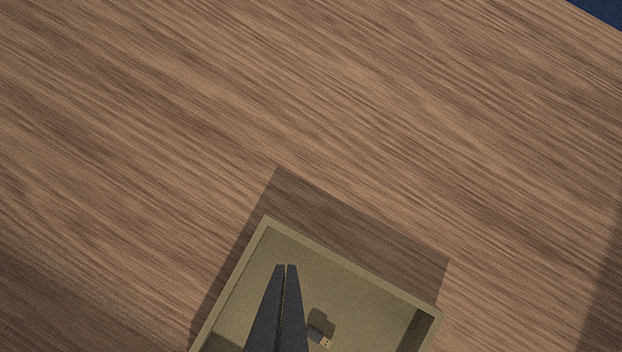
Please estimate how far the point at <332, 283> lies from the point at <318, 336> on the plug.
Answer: 5.4 cm
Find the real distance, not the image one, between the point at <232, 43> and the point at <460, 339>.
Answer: 40.9 cm
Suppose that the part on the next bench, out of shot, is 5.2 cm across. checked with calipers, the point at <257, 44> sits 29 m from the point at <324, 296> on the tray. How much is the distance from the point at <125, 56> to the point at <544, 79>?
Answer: 47.2 cm
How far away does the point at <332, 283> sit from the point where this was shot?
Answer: 39.3 cm
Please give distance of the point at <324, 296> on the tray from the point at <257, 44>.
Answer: That 29 m doesn't fit this picture. I'd estimate 28.9 cm.
